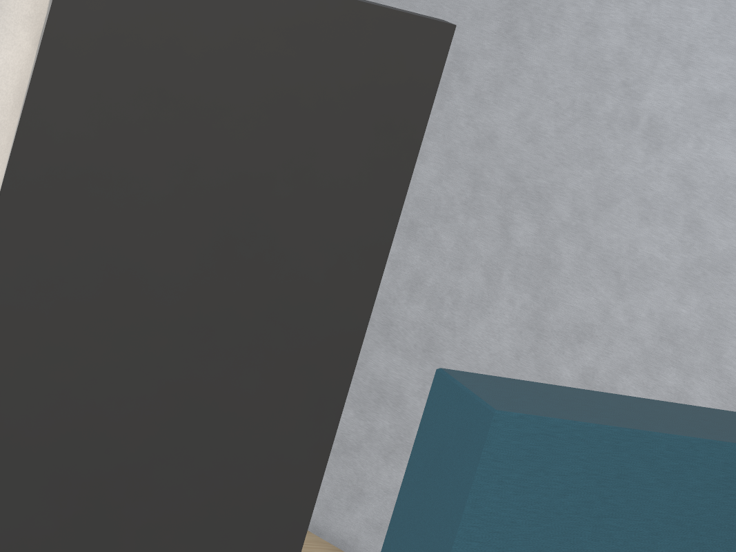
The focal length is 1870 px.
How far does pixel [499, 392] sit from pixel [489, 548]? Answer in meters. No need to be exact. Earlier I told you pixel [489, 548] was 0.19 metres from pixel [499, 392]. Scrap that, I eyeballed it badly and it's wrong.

0.22

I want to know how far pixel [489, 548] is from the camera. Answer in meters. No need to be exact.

2.65

